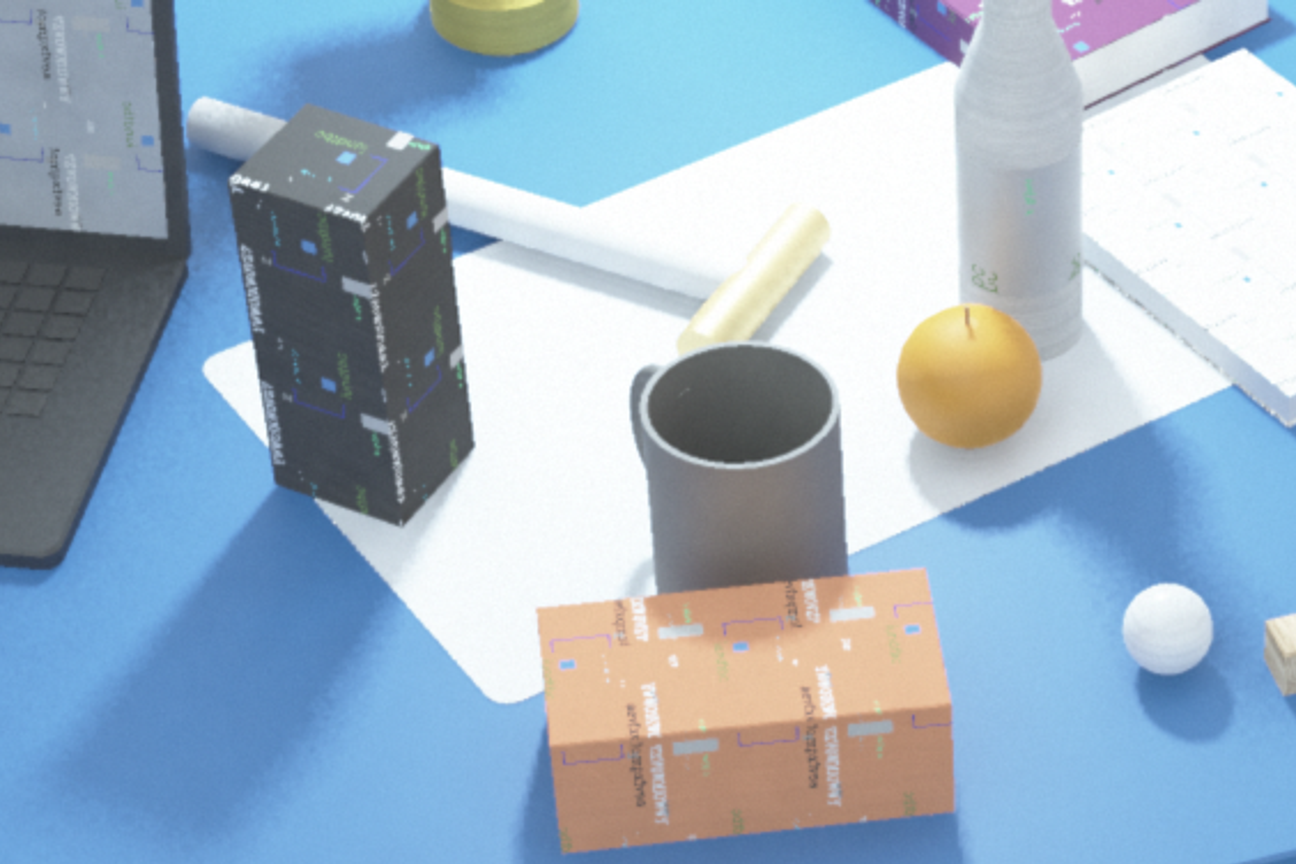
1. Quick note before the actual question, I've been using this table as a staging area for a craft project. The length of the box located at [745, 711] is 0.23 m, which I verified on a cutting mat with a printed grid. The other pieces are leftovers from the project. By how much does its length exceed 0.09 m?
0.14 m
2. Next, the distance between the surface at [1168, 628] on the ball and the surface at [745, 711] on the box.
0.27 m
